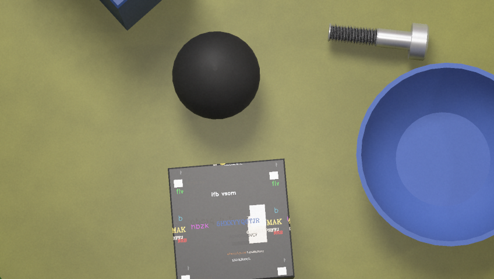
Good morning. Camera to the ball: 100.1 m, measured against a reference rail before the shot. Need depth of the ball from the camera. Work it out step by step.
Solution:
100.1 m can't be right, so I'll go by the picture.
Real size ≈ 5.3 cm
Edges: (172, 75), (259, 75)
Size in pixels = 259 - 172 = 87 px
Focal length ≈ 1650 px
Distance = focal length * real size / size in pixels = 1650 * 5.3 / 87 = 100.5 cm
